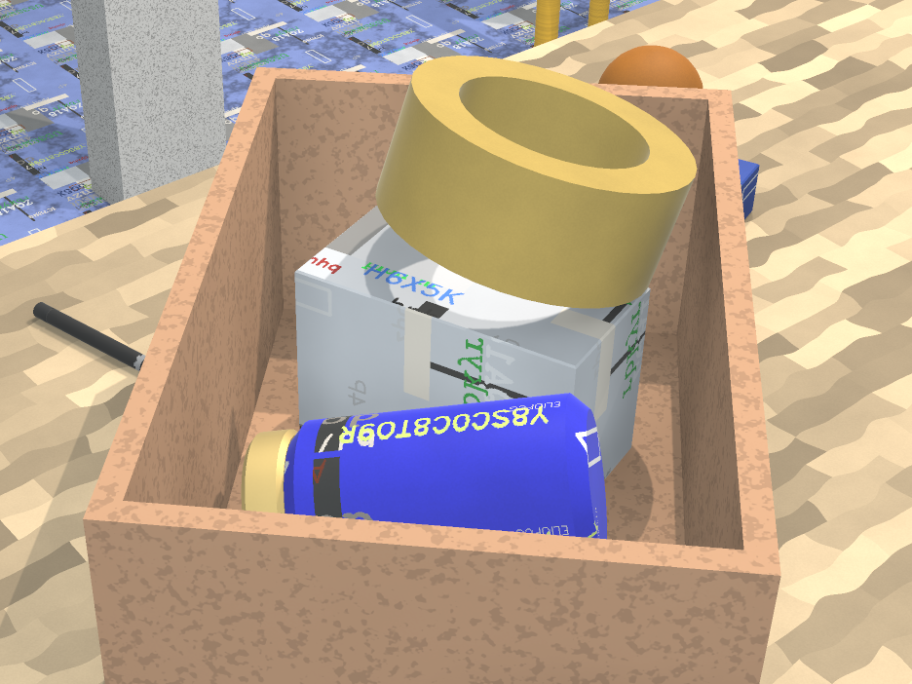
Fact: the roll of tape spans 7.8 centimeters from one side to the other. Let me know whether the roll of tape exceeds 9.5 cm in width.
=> no
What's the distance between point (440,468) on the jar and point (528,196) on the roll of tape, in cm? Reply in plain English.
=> Going straight from point (440,468) on the jar to point (528,196) on the roll of tape covers 7.8 cm.
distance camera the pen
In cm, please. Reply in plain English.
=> The distance from the camera to the pen is 55.5 cm.
